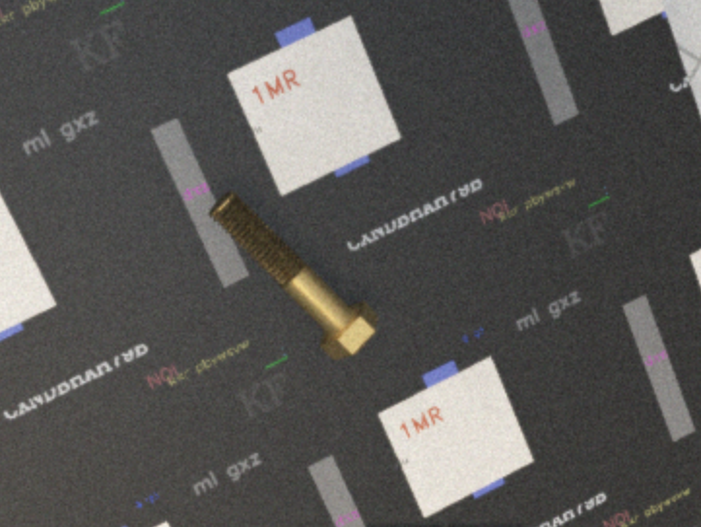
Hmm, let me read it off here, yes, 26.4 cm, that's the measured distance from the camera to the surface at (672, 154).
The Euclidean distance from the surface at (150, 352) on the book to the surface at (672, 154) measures 11.5 cm.
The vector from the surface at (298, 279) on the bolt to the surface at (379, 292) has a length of 2.1 cm.
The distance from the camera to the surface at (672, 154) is 26.4 cm.
